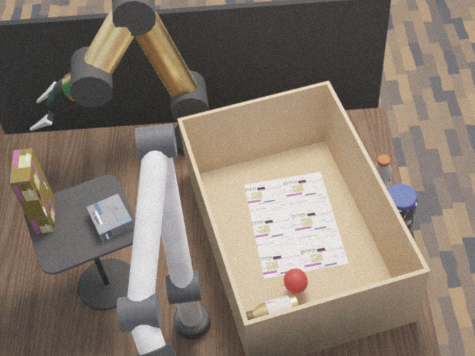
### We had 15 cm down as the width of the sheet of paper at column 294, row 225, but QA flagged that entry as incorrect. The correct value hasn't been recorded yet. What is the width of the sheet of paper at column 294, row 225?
About 21 cm

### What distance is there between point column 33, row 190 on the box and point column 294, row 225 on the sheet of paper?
About 69 cm

